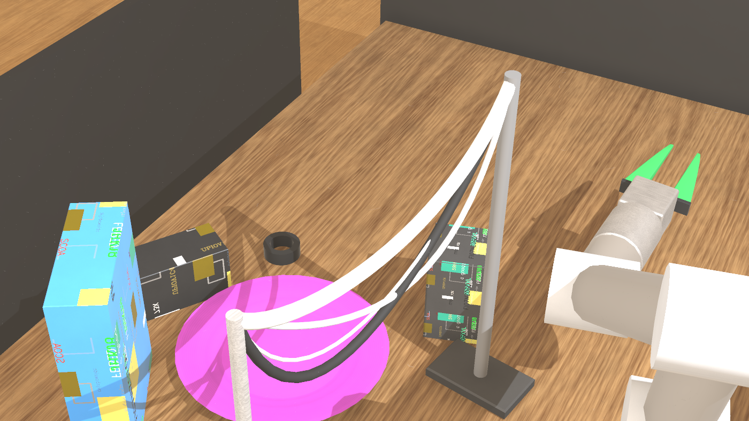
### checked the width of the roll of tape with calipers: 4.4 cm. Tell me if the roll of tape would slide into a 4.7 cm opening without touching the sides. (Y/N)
Y

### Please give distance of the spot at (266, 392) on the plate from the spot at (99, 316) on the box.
It comes to 25.6 cm.

